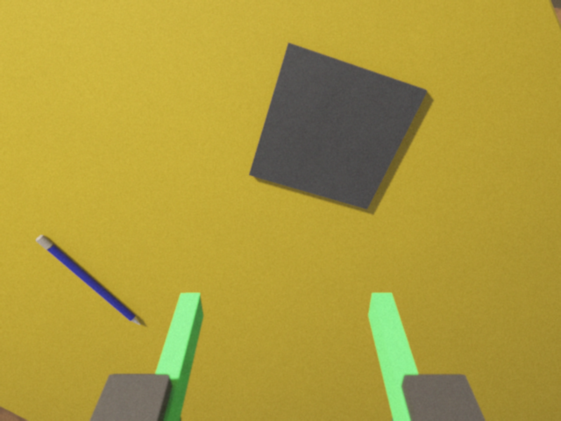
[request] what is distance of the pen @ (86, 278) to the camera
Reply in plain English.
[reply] The pen @ (86, 278) has a depth from the camera of 370 mm.
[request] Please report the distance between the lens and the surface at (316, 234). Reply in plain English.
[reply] The z-distance from the camera to the surface at (316, 234) is 344 mm.
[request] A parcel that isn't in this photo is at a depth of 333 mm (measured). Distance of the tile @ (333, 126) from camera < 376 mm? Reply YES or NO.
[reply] YES
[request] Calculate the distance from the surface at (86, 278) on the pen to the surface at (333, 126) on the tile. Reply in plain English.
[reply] The segment joining the surface at (86, 278) on the pen and the surface at (333, 126) on the tile has a length of 273 mm.
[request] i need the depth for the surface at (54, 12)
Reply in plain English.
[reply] The distance between the lens and the surface at (54, 12) is 255 mm.
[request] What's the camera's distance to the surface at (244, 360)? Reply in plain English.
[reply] The surface at (244, 360) has a depth from the camera of 438 mm.
